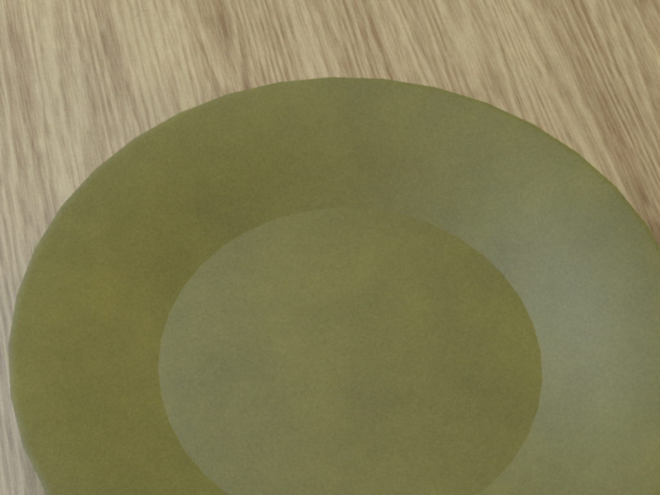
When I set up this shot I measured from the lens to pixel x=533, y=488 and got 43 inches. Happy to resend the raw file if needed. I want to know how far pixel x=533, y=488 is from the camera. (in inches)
43 inches
